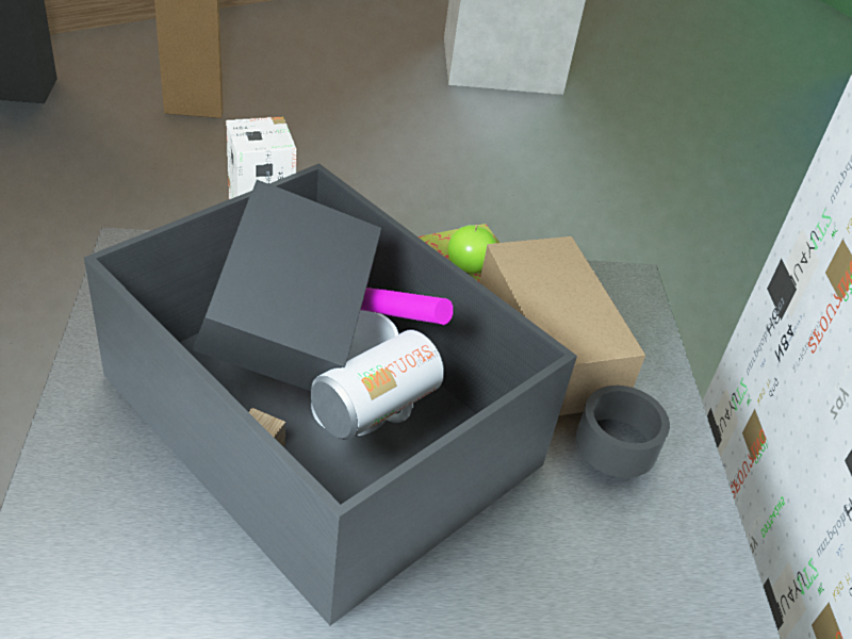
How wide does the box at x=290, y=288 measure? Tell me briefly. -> Around 133 mm, I'd say.
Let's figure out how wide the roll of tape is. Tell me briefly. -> I'd say 90 mm.
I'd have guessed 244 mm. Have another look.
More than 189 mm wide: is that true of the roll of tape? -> no
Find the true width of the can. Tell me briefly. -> Probably around 65 mm.
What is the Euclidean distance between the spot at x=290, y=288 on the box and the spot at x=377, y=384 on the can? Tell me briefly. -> The distance is about 125 mm.
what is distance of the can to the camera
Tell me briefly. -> Depth: 879 mm.
